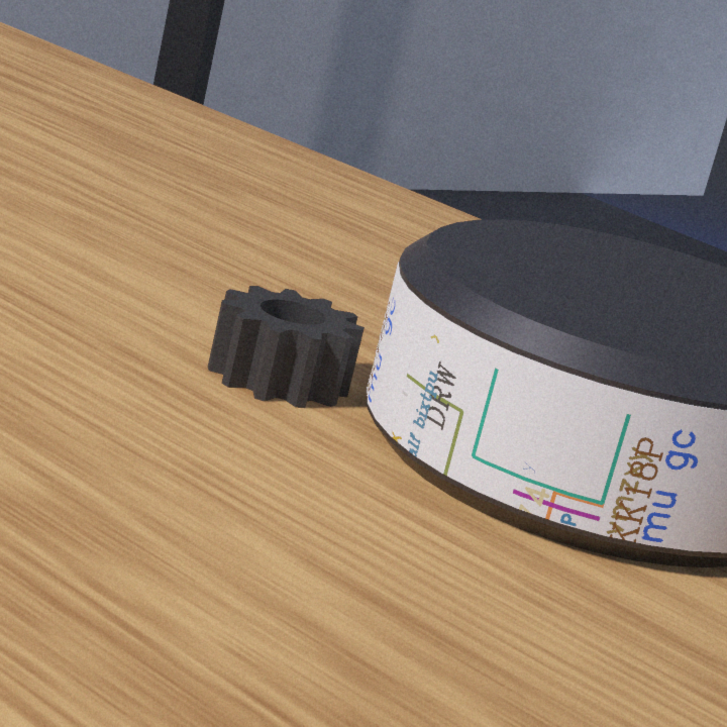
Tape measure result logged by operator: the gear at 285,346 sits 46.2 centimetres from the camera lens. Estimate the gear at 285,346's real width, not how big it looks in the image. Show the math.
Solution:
Depth ≈ 46.2 cm (given)
Opposite edges: (215, 331), (354, 362)
Span in the image = √((354 - 215)² + (362 - 331)²) = 142 px
Focal length ≈ 1910 px
Physical span = depth · span in the image / focal length = 46.2 · 142 / 1910 = 3.4 cm
